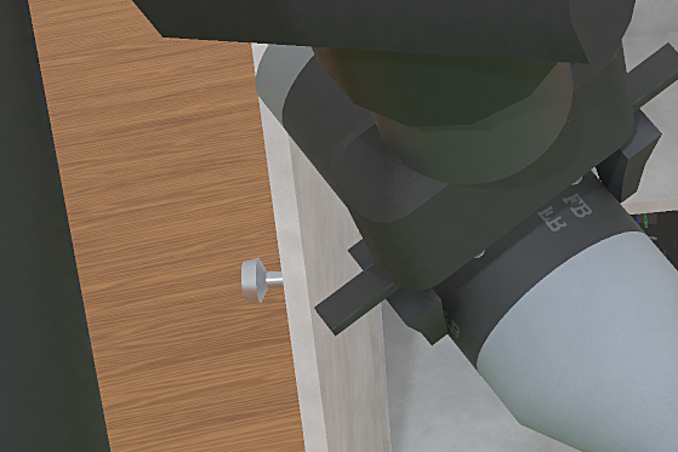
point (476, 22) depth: 0.424 metres.
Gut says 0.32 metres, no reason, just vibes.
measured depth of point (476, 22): 0.424 metres.
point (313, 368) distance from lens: 1.349 metres.
